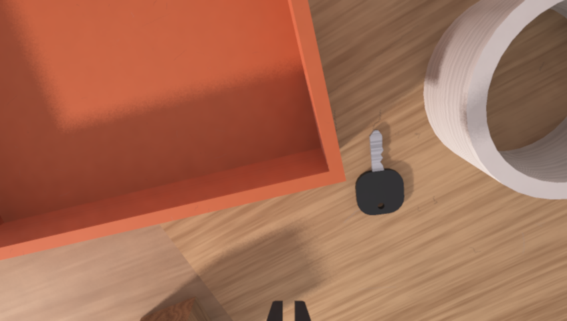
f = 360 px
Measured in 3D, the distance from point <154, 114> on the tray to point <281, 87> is 70 mm.
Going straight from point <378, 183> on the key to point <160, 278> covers 148 mm.
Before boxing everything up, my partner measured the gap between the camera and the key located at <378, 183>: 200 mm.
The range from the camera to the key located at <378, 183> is 200 mm.
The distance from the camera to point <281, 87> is 185 mm.
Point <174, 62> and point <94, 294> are 156 mm apart.
